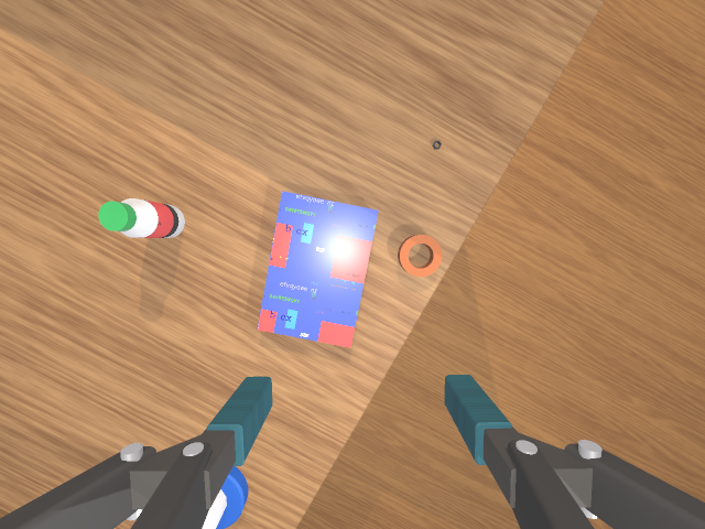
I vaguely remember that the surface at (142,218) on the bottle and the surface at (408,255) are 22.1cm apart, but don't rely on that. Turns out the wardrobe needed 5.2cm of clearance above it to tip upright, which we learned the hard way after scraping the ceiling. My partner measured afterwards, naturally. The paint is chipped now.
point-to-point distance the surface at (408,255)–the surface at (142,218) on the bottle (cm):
30.4
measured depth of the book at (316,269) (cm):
40.5
